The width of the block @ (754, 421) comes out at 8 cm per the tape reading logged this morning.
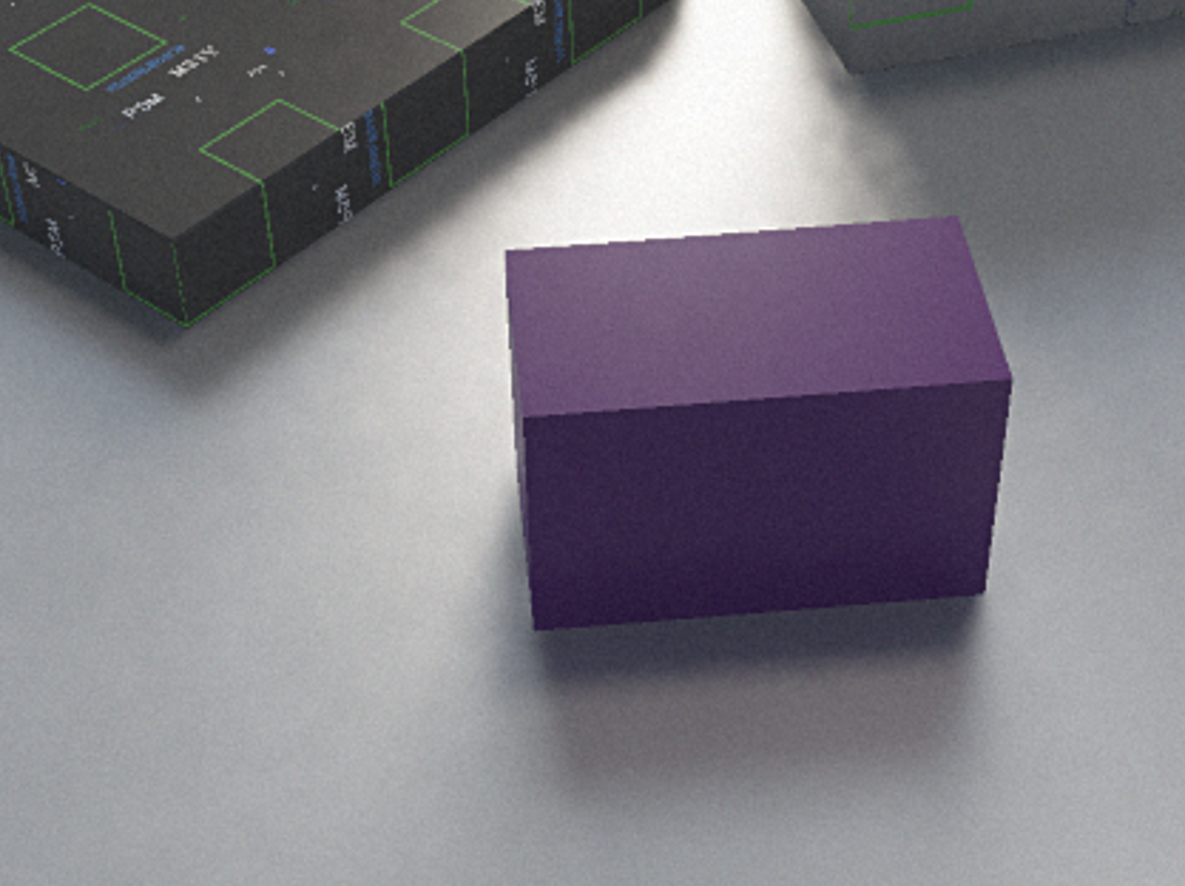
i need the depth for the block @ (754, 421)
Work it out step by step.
Physical span ≈ 8.0 cm (given)
Endpoints: (517, 440), (1007, 403)
Apparent span = √((1007 - 517)² + (440 - 403)²) = 491 px
Focal length ≈ 2440 px
Depth = focal length × physical span / apparent span = 2440 × 8.0 / 491 = 39.8 cm
